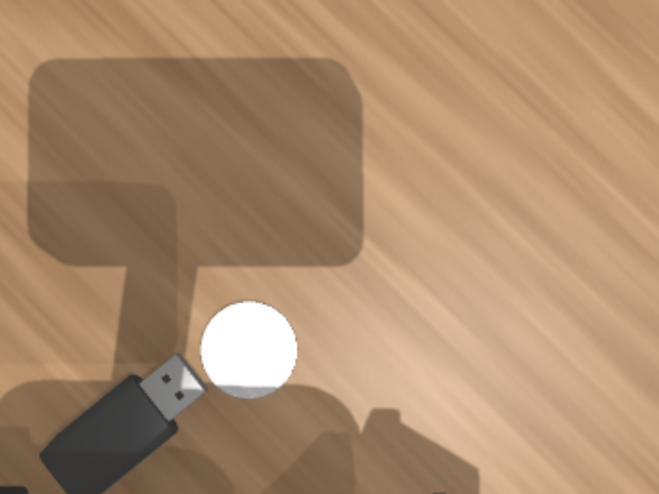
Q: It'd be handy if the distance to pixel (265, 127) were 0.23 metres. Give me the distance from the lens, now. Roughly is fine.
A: ~0.17 metres
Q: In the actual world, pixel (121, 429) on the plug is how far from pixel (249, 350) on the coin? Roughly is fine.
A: ~0.04 metres
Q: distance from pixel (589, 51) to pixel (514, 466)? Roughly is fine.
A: ~0.11 metres
